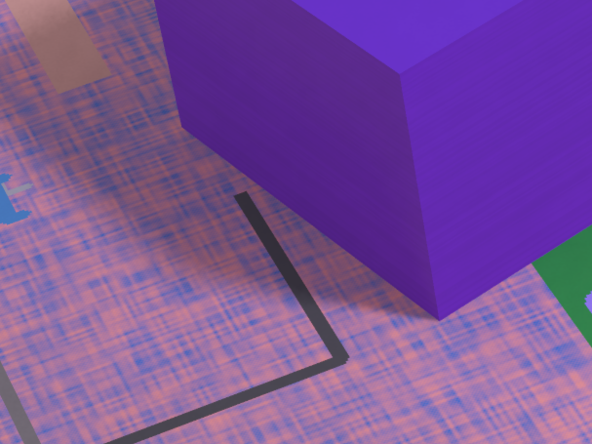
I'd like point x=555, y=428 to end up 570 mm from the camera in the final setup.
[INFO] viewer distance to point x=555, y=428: 731 mm.
